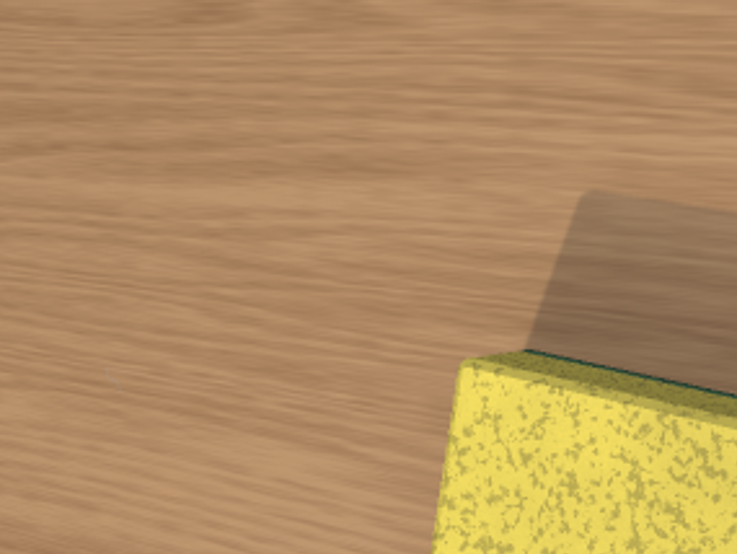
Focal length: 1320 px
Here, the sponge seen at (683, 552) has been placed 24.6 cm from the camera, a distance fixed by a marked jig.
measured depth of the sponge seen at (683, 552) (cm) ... 24.6
